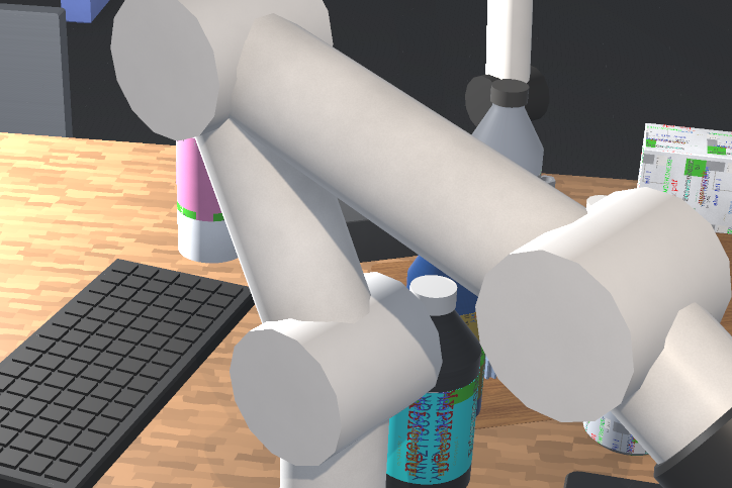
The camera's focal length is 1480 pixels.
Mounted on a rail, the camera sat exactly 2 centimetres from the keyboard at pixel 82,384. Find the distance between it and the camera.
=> I think there's been a mix-up: it looks like 106 centimetres, not 2 centimetres.
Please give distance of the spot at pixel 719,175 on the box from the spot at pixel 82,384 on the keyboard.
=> 61 centimetres
